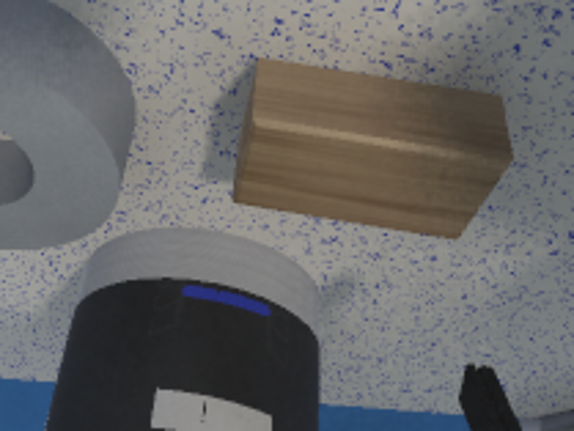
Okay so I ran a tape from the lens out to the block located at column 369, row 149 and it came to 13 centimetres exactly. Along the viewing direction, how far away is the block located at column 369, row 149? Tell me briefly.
Using the given value, 13 centimetres.
